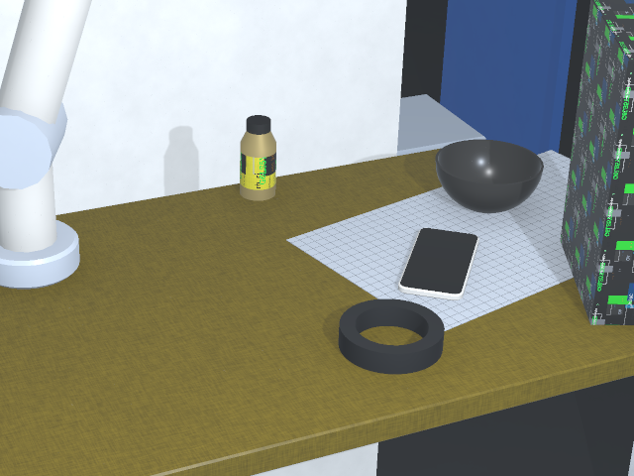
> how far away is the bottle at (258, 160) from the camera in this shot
Approximately 5.7 ft.
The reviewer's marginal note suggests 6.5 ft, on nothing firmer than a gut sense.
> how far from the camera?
Approximately 5.7 ft.
